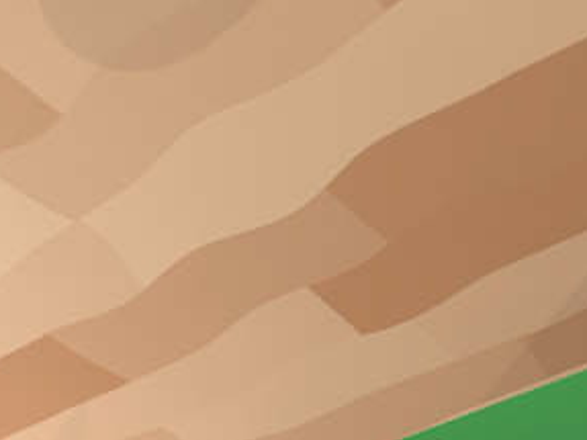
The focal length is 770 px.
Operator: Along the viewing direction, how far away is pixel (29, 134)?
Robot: 0.261 m.
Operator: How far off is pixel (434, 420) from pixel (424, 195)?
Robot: 0.156 m.
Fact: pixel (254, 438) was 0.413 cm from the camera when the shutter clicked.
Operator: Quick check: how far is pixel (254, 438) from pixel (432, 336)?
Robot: 0.114 m.
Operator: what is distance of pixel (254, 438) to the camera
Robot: That 0.413 cm doesn't fit this picture. I'd estimate 0.413 m.
